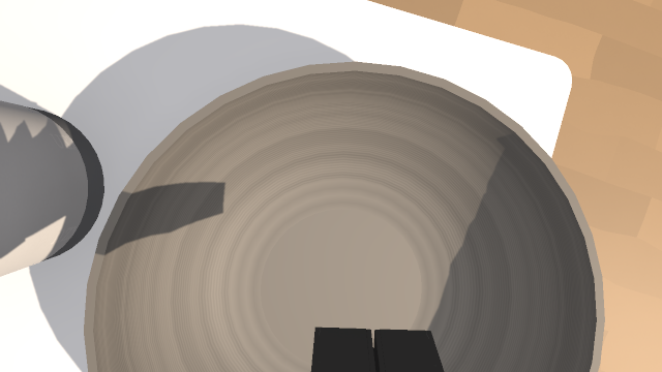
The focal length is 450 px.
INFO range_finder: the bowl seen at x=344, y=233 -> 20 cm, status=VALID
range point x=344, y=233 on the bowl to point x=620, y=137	13.6 cm.
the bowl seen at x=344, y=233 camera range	20 cm.
